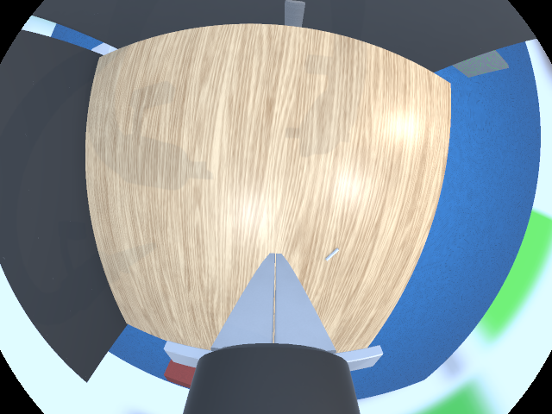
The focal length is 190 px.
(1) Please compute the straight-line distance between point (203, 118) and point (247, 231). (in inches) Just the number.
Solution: 9.2
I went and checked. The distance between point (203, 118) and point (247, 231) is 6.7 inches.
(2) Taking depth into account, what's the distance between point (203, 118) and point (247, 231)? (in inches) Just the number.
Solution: 6.7
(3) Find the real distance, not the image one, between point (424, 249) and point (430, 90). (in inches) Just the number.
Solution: 47.5
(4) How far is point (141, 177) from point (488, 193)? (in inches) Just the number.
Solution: 79.9
